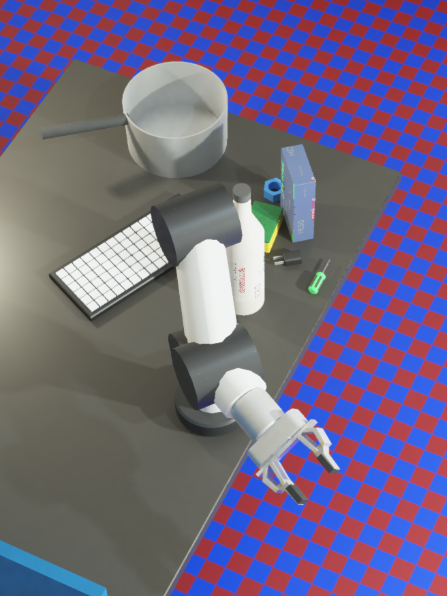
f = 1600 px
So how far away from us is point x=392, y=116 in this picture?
3.96 m.

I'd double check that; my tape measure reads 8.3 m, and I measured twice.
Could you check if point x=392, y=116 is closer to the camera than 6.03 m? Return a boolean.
False

